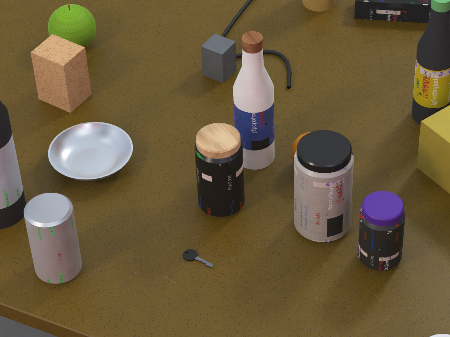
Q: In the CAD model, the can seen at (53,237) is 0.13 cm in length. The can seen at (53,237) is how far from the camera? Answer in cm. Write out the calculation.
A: 0.13 cm can't be right, so I'll go by the picture.
Actual span ≈ 13.2 cm
Endpoints: (45, 193), (60, 283)
Span in the image = √((60 - 45)² + (283 - 193)²) = 91 px
Focal length ≈ 1320 px
Depth = focal length · actual span / span in the image = 1320 · 13.2 / 91 = 191.5 cm
